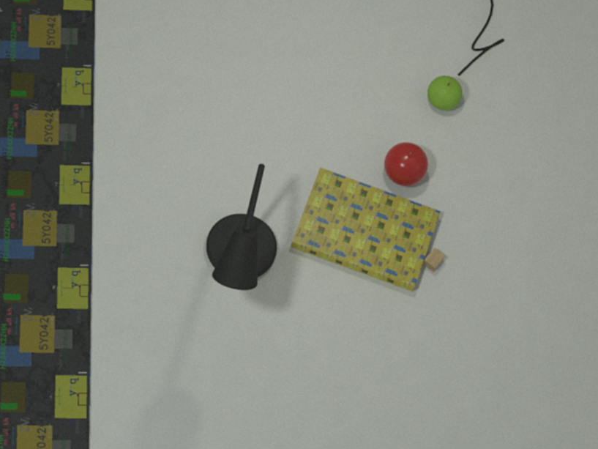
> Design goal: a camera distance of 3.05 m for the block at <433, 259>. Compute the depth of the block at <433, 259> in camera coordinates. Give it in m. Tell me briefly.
About 3.55 m.
